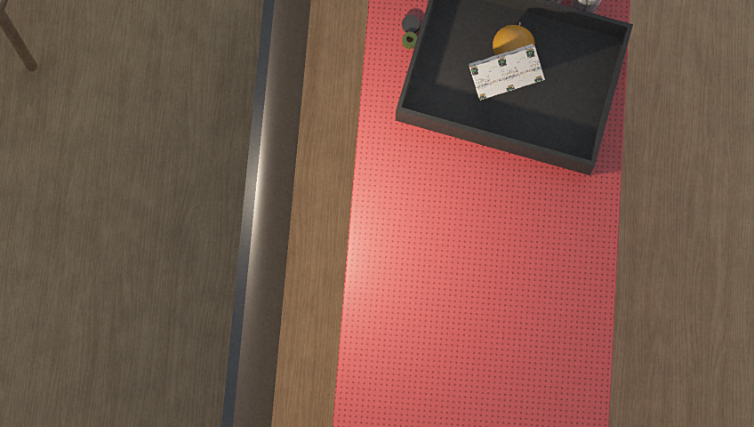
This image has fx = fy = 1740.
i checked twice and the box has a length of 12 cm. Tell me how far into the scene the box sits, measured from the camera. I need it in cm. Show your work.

Physical size = 12.0 cm (from the question)
Edge pixels: (474, 82), (539, 61)
Size in pixels = sqrt((539 - 474)**2 + (82 - 61)**2) = 68 px
Depth = focal length * physical size / size in pixels = 1740 * 12.0 / 68 = 307.1 cm
